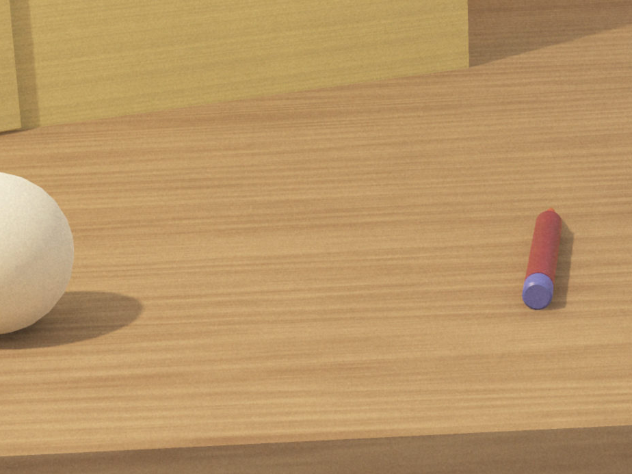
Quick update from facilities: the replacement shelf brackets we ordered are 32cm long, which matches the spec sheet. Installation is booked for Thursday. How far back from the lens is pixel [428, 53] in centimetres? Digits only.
120.5
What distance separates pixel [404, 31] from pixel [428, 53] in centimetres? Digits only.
2.4
